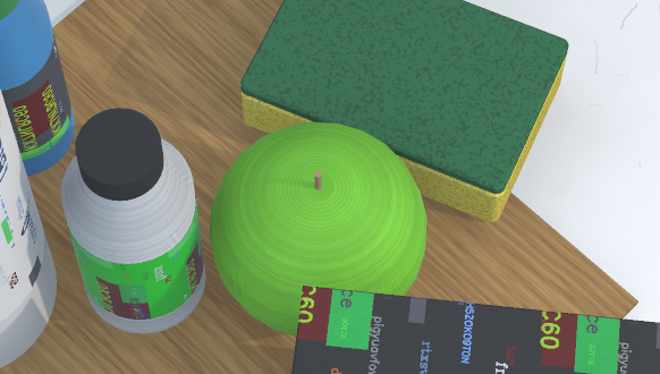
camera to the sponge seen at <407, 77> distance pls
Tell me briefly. The sponge seen at <407, 77> has a depth from the camera of 31 inches.
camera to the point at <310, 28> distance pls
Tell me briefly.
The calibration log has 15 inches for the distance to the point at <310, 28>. The point at <310, 28> sits 15 inches from the camera.
